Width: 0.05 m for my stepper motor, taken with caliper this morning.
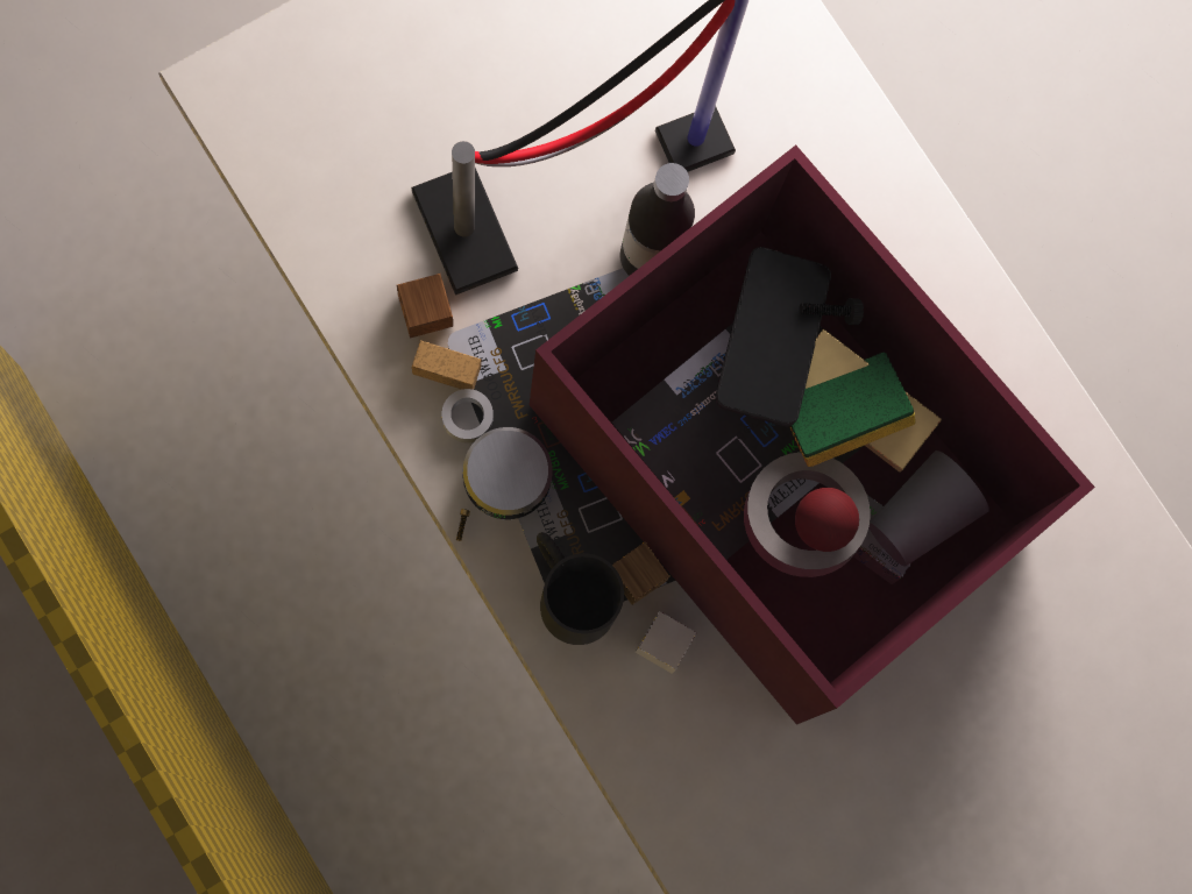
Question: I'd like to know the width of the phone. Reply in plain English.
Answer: That'd be about 0.08 m.

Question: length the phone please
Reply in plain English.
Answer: It's 0.16 m long.

